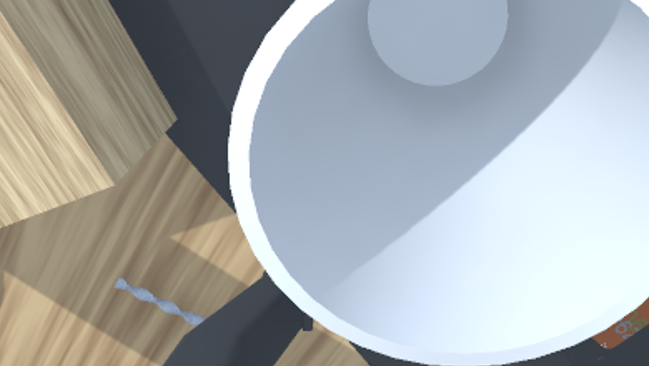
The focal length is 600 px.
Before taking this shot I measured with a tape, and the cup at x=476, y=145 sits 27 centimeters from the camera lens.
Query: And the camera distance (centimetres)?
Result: 27 centimeters
